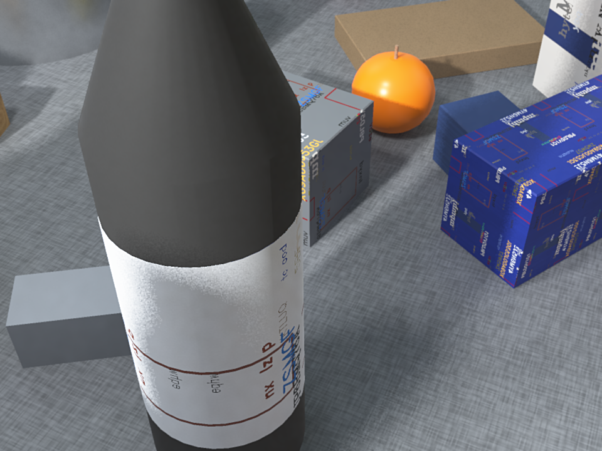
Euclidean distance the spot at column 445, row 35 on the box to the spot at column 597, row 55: 14cm
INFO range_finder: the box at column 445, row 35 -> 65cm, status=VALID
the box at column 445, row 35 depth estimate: 65cm
